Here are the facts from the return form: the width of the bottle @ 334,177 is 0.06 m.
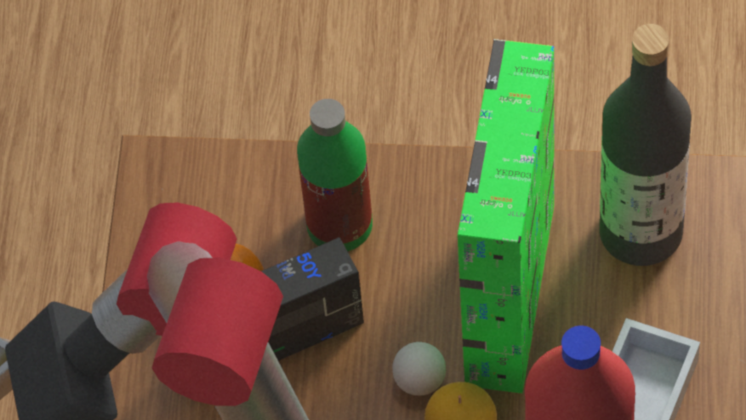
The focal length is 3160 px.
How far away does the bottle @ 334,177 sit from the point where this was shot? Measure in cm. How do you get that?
True size = 6.0 cm, as given
Edge pixels: (300, 178), (367, 171)
Size in the image = √((367 - 300)² + (178 - 171)²) = 67 px
Depth = focal length · true size / size in the image = 3160 · 6.0 / 67 = 283.0 cm
